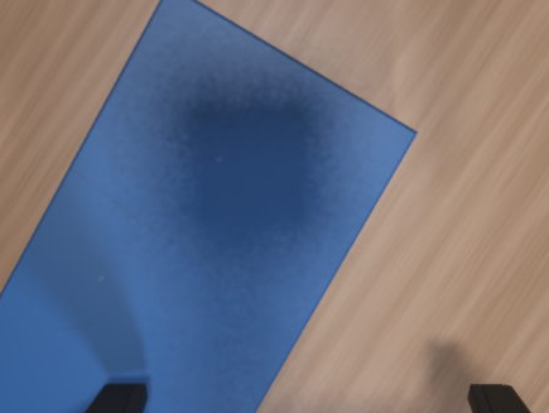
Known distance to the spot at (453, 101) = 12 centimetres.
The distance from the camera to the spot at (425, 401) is 13.1 centimetres.
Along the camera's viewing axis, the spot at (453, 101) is 12 centimetres out.
